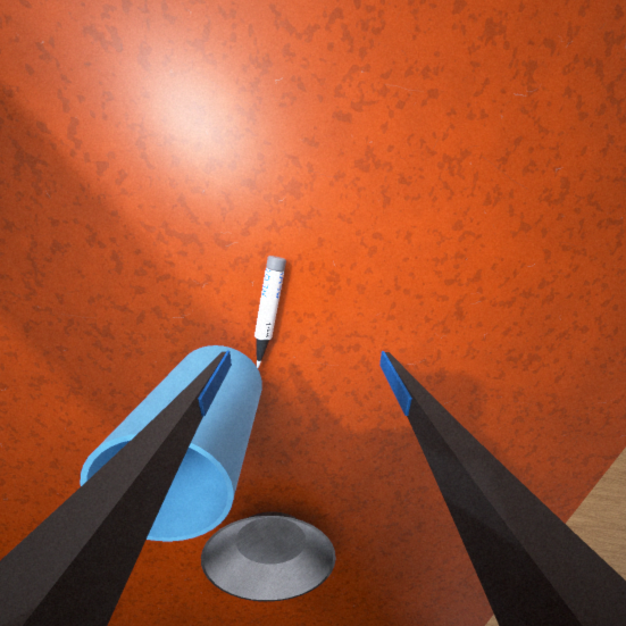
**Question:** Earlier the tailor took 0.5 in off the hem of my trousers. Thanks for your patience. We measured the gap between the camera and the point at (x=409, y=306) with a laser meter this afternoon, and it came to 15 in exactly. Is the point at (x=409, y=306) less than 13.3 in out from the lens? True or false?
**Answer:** False.

